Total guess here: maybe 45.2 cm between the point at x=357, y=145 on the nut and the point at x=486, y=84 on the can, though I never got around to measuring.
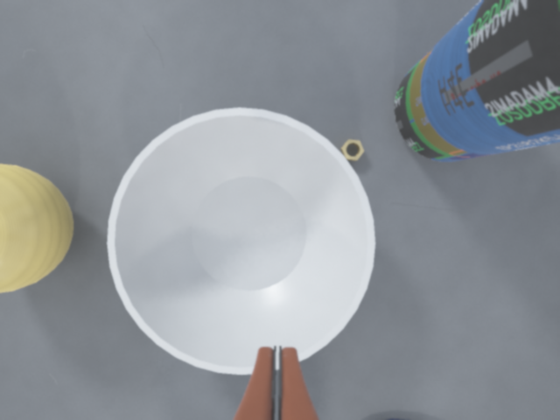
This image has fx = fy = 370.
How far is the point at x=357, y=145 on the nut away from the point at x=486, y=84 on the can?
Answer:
Somewhere around 8.3 cm.
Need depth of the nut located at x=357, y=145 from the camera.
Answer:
I'd say 18.4 cm.
